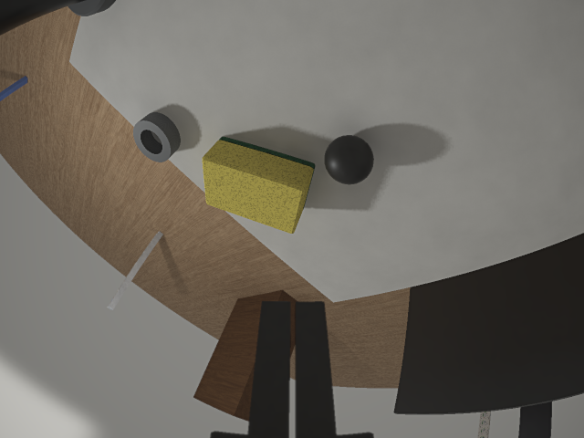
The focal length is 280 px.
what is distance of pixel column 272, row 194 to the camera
Estimated at 0.243 meters.

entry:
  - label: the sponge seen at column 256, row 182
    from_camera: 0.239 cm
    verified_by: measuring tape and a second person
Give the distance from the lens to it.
That 0.239 cm doesn't fit this picture. I'd estimate 0.239 meters.

